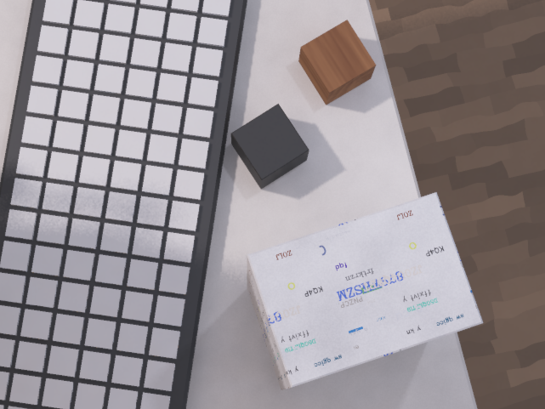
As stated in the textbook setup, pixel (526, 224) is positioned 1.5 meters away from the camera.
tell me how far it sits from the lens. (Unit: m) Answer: 1.5 meters
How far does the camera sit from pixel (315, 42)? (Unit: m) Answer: 0.745 meters
